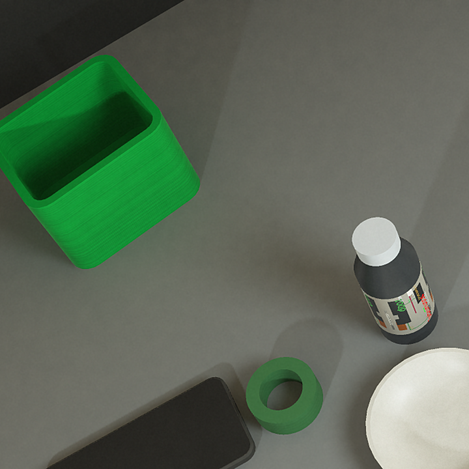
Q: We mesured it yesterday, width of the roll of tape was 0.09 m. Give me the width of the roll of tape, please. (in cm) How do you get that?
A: True span = 9.0 cm (from the question)
No estimate is needed, so the answer is 9.0 cm.
